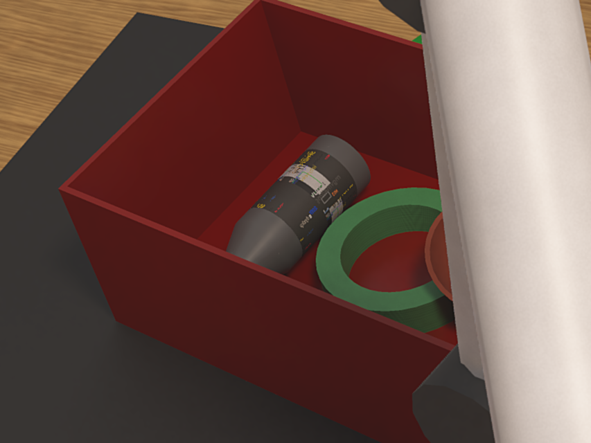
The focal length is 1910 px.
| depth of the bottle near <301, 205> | 1.21 m |
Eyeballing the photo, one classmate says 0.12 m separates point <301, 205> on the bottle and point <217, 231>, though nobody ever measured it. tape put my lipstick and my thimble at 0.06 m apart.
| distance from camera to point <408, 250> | 1.22 m |
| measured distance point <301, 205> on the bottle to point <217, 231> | 0.08 m |
